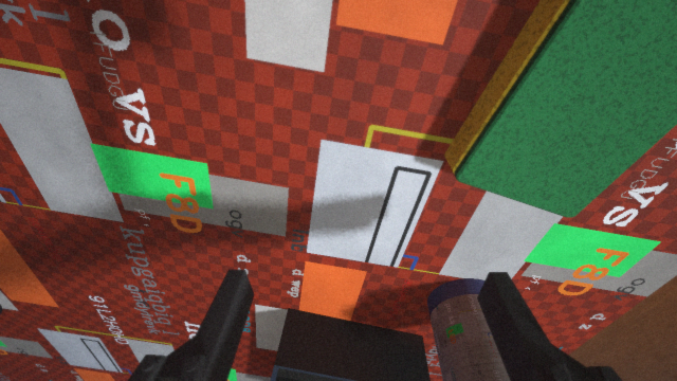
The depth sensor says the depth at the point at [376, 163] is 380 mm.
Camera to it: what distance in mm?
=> 380 mm.
